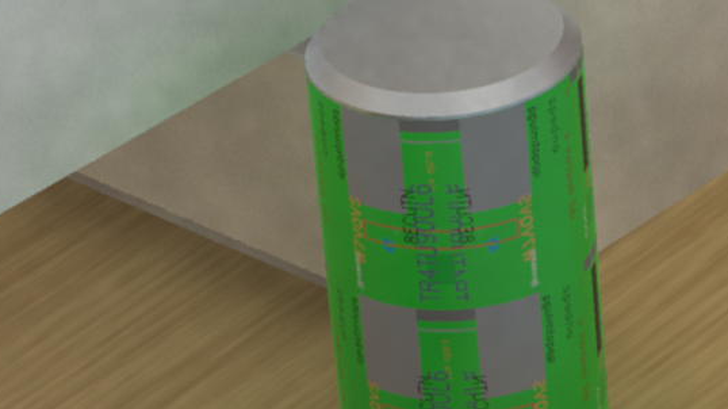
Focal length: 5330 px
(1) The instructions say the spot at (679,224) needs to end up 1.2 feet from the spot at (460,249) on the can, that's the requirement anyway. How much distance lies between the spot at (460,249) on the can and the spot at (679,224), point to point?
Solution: 0.6 feet.
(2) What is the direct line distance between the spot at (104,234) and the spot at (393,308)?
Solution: 0.6 feet.
